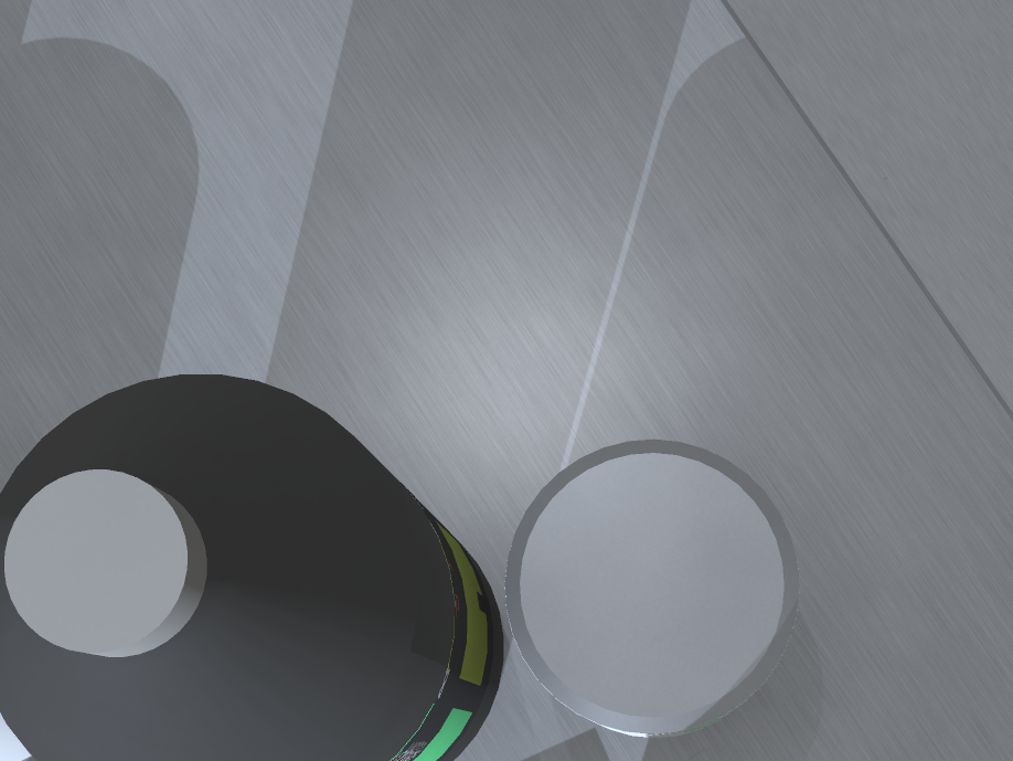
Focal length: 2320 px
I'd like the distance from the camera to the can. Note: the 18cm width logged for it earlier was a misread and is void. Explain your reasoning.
Physical span ~ 7.3 cm
Edge pixels: (548, 690), (755, 483)
Apparent span = sqrt((755 - 548)**2 + (690 - 483)**2) = 293 px
Distance = focal length * physical span / apparent span = 2320 * 7.3 / 293 = 57.8 cm
